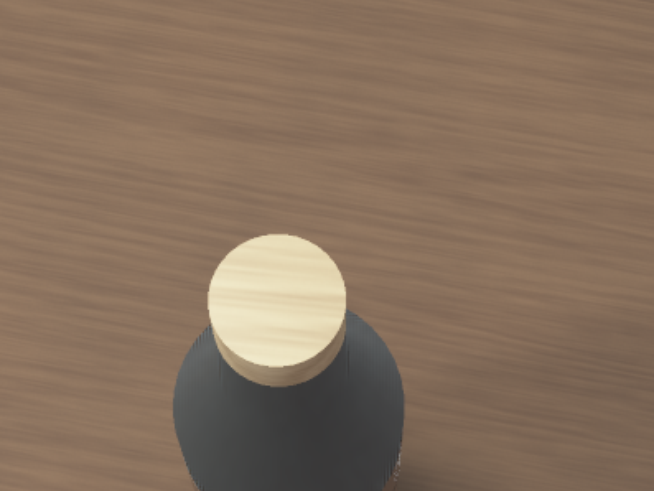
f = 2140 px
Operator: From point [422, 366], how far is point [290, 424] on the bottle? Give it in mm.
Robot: 196
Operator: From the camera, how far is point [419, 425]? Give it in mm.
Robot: 691
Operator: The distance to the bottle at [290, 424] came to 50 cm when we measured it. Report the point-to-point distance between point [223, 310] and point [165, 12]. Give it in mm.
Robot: 290
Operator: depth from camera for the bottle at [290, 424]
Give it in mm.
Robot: 500
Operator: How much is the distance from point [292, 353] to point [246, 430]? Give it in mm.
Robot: 60
